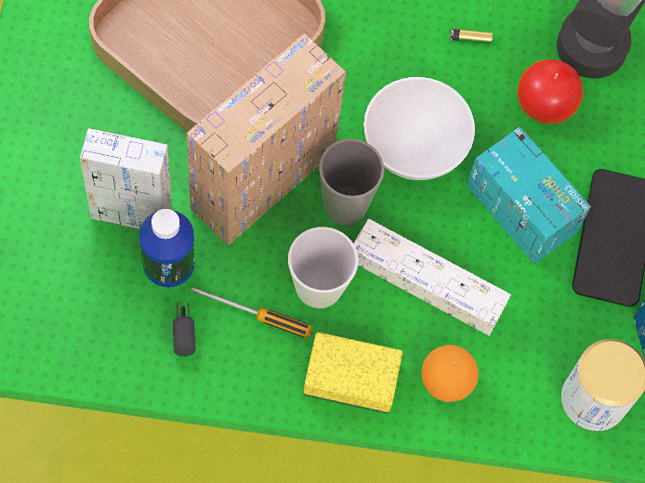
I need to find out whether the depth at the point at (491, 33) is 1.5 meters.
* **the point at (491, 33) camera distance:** 2.1 meters.
